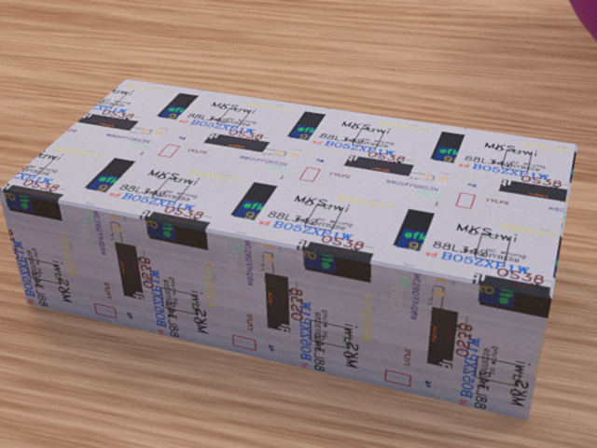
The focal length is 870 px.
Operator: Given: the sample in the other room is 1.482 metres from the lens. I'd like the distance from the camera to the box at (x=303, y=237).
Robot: 0.258 metres
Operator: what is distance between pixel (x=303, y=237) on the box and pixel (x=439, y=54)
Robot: 0.256 metres
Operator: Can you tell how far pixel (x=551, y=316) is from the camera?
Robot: 0.301 metres
